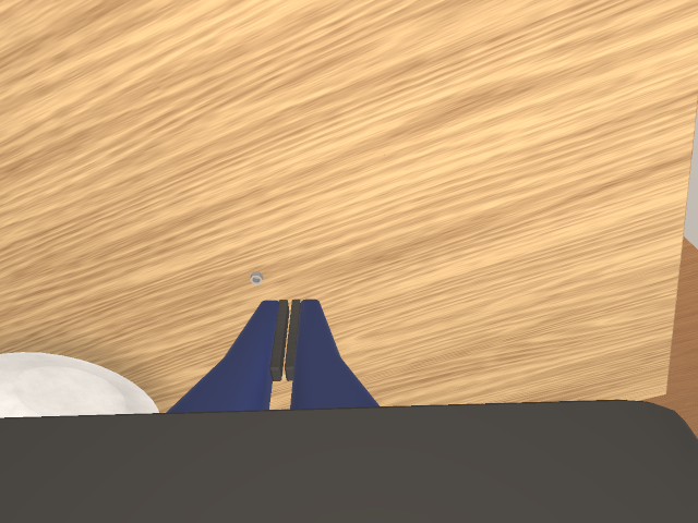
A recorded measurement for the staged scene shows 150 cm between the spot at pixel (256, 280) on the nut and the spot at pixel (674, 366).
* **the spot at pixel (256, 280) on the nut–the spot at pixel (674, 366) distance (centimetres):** 150
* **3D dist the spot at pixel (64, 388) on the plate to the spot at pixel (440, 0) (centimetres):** 38.6
